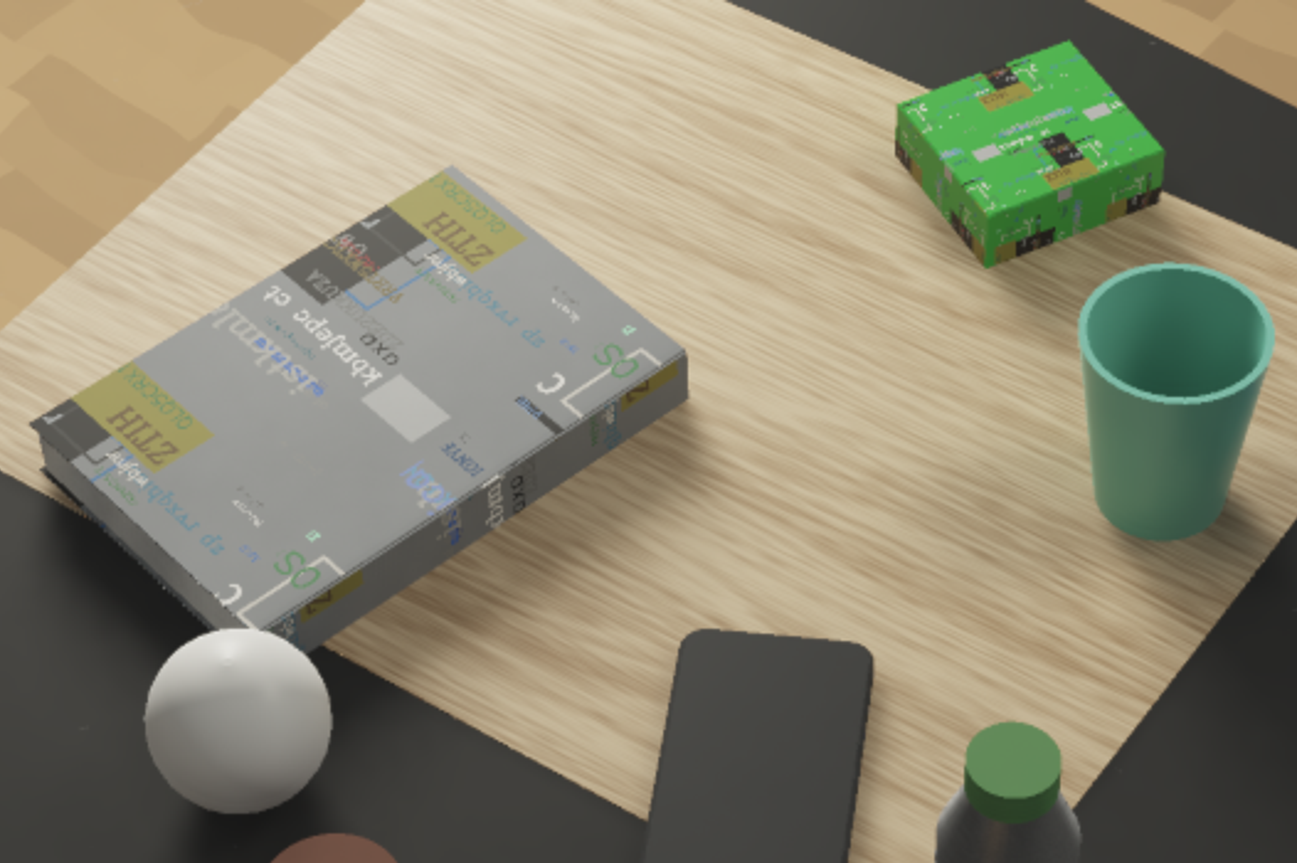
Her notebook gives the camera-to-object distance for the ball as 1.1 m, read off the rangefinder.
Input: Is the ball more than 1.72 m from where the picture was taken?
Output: no
